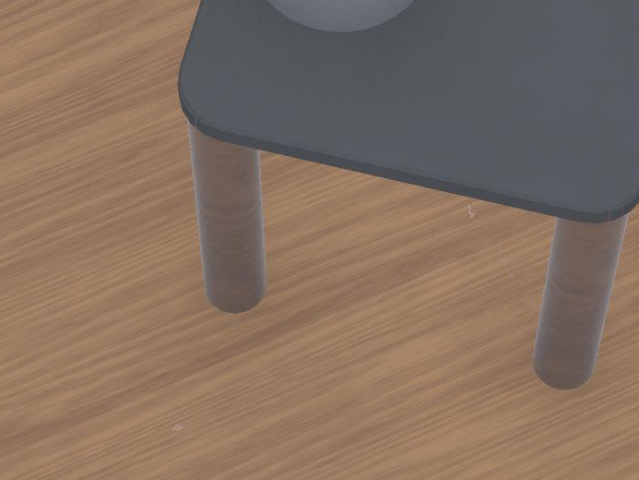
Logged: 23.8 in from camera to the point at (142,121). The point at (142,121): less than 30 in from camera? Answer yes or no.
Yes
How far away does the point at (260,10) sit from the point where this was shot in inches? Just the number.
20.4
